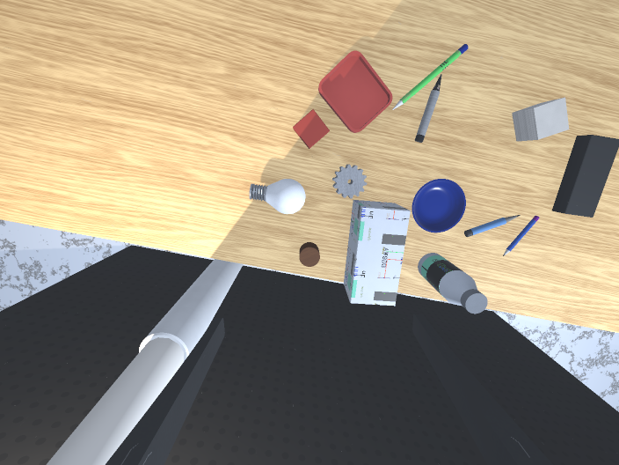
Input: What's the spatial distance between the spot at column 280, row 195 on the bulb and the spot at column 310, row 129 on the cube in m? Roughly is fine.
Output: About 0.11m.
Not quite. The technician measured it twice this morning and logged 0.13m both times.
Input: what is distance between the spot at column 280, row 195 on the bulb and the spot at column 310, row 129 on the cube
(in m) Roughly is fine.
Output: Straight line: 0.13m.
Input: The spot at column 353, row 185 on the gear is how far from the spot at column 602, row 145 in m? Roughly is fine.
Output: It comes to 0.48m.
